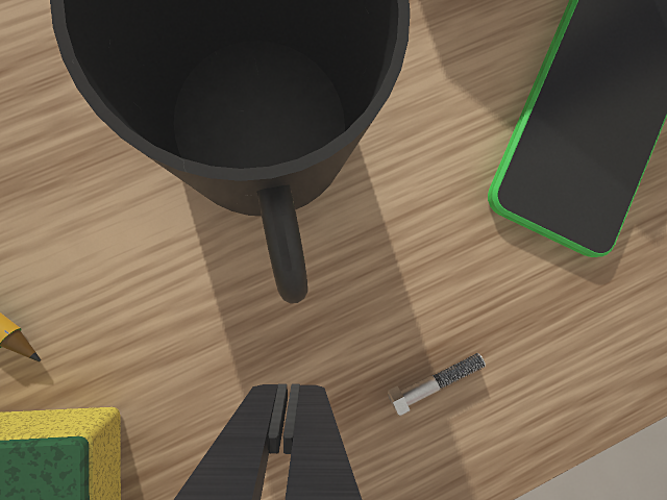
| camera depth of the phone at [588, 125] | 21.7cm. |
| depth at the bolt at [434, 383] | 20.6cm. |
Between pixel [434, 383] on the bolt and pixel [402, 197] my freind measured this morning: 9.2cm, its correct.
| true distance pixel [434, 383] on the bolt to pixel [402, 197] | 9.2cm. |
